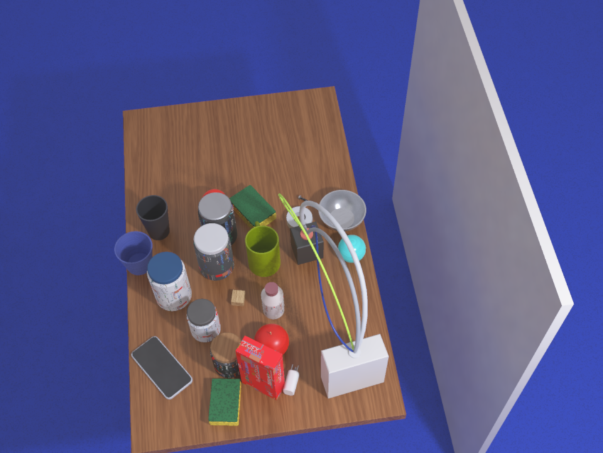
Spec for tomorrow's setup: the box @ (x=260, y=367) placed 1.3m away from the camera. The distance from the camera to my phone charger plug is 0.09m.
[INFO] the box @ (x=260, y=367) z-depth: 1.62m
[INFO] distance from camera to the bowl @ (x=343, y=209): 2m
